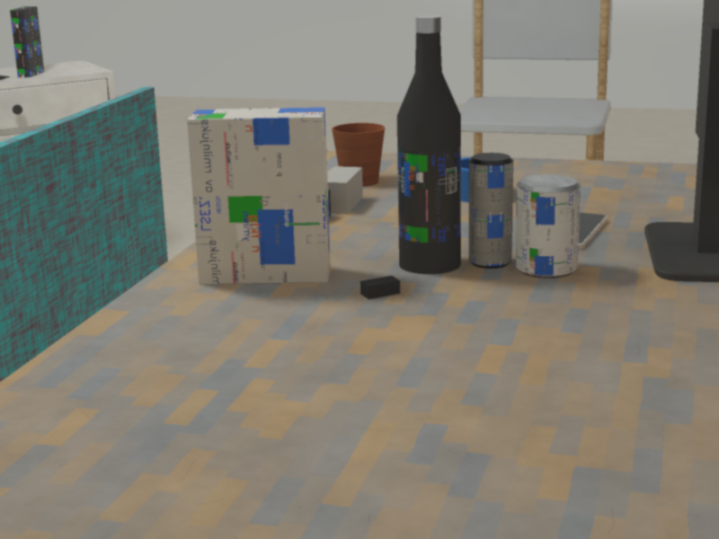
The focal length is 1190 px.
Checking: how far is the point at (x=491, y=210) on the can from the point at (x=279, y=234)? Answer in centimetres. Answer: About 25.3 centimeters.
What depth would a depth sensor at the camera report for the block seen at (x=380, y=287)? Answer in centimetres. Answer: About 135.2 centimeters.
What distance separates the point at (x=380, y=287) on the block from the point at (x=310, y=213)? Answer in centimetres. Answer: About 12.2 centimeters.
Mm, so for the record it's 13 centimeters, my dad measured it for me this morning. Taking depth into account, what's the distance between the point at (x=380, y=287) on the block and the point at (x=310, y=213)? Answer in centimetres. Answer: 13 centimeters.
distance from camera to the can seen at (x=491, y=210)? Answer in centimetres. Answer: About 151.3 centimeters.
